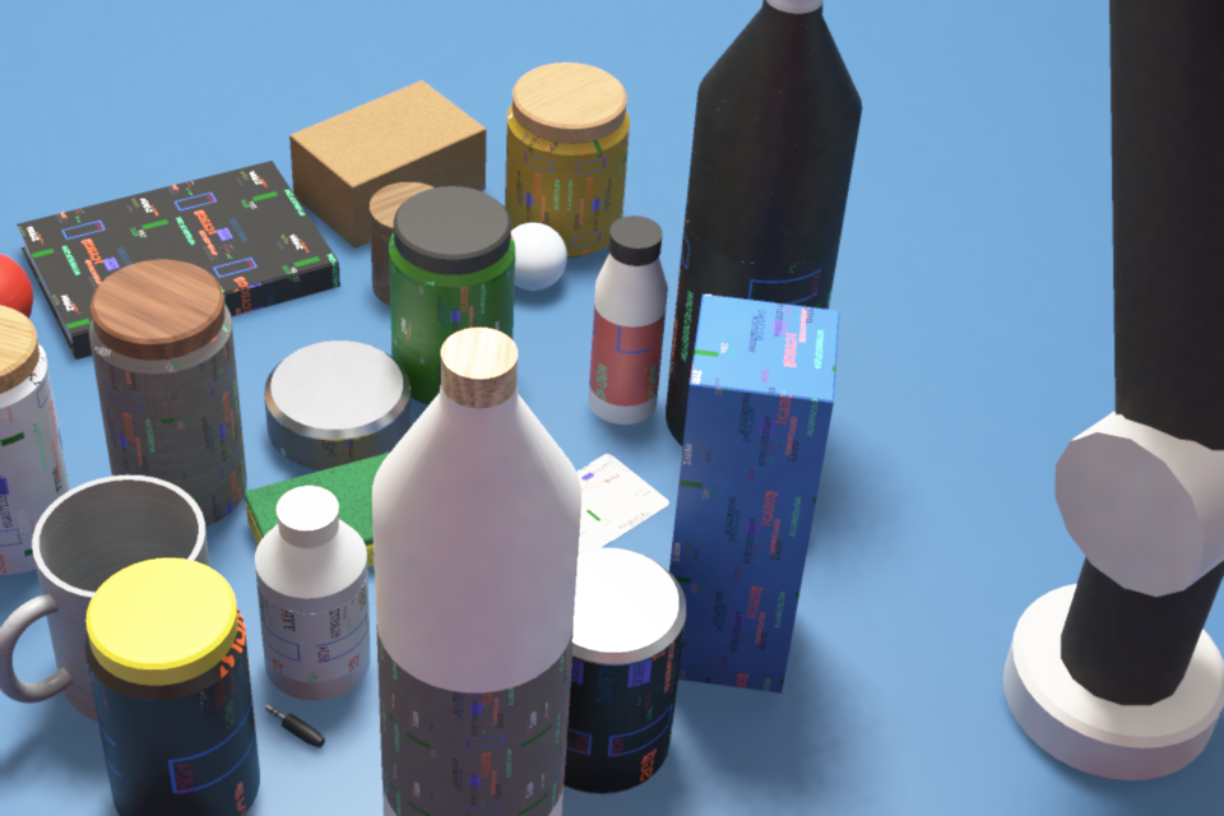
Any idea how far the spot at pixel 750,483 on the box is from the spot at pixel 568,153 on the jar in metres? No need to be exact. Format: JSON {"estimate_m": 0.37}
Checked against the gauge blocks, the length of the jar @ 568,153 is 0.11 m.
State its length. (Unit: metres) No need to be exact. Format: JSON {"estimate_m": 0.11}
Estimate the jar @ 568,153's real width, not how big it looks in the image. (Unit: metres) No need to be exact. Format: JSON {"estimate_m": 0.07}
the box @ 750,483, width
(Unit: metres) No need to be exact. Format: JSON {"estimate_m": 0.06}
